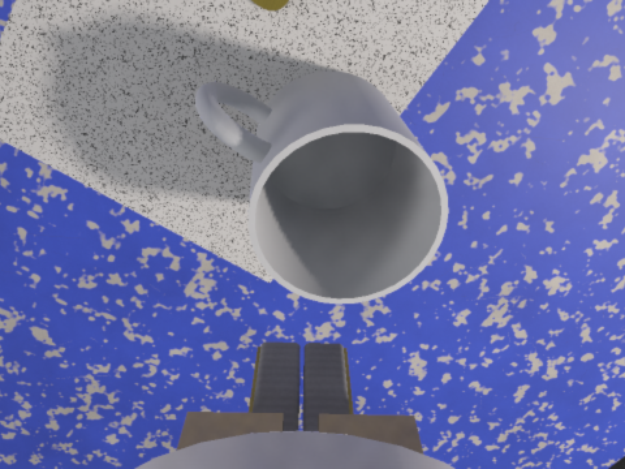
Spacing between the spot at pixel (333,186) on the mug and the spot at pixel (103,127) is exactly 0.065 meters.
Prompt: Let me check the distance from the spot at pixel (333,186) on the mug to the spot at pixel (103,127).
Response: From what you told me, 0.065 meters.

